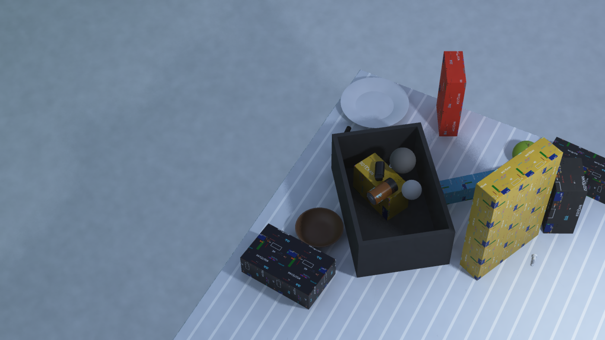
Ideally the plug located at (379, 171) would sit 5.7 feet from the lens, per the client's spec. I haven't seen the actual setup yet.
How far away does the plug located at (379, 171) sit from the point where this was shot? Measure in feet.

~7.1 feet

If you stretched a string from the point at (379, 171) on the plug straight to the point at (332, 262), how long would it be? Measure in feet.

~0.8 feet

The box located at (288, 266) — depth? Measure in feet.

~6.8 feet

